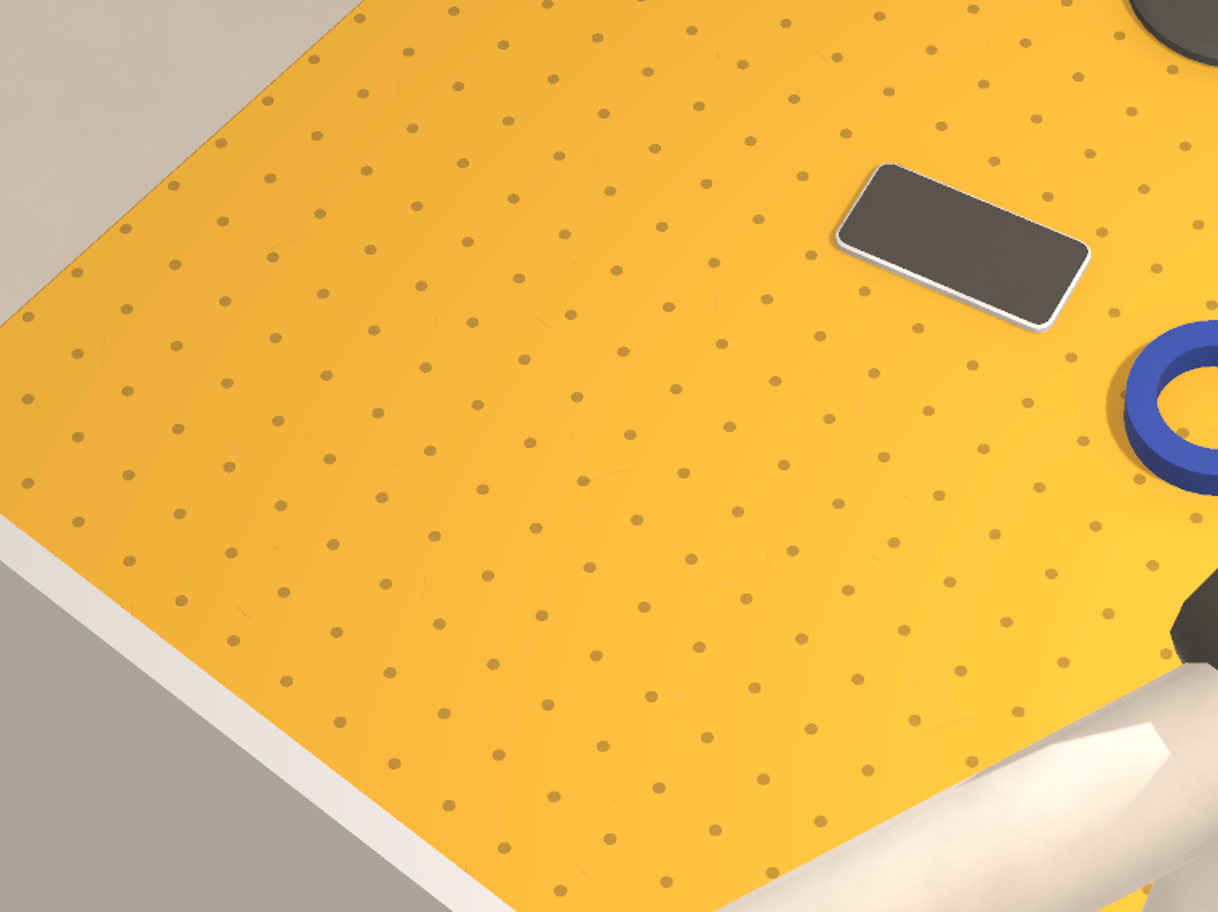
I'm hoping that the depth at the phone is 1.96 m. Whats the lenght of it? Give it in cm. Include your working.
Distance from the camera: about 266.4 cm
Endpoints: (856, 201), (1071, 292)
Size in the image = sqrt((1071 - 856)^2 + (292 - 201)^2) = 233 px
Focal length: about 4220 px
Real size = distance from the camera * size in the image / focal length = 266.4 * 233 / 4220 = 14.7 cm
